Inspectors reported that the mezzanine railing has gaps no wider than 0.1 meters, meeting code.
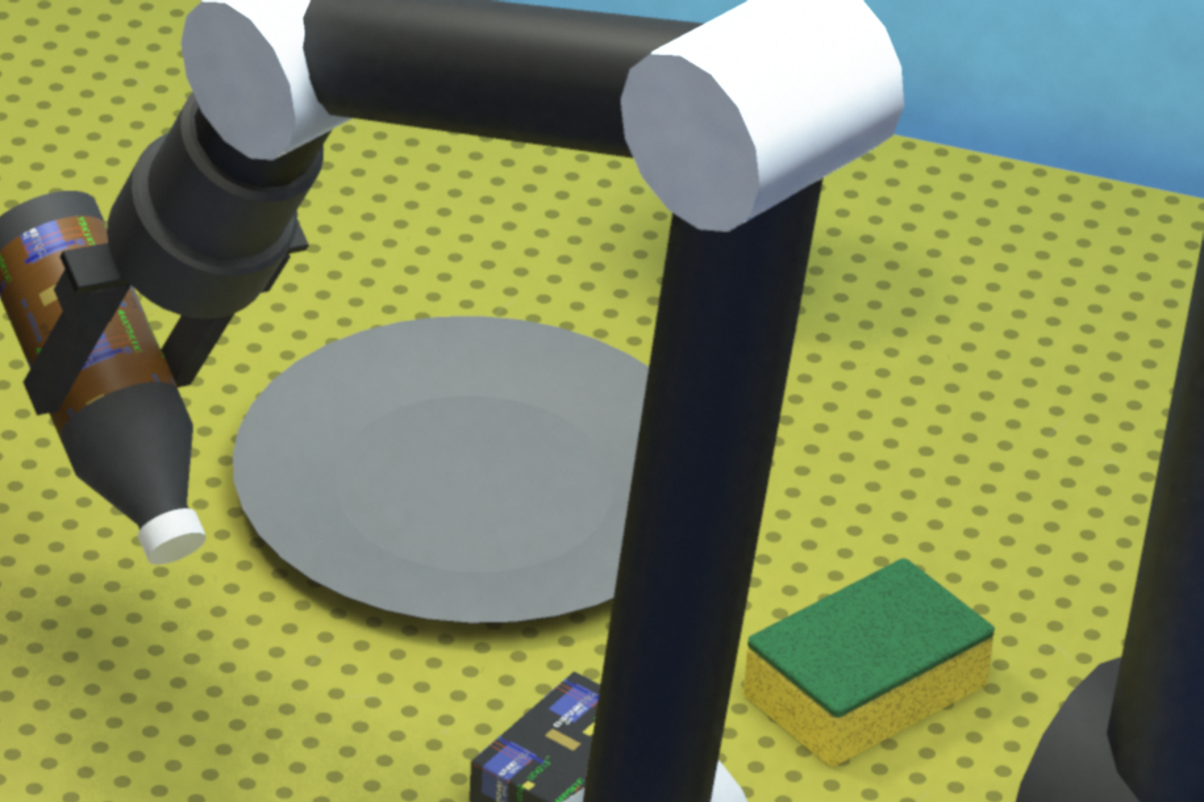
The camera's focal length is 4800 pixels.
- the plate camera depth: 2.56 meters
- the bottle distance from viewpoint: 2.29 meters
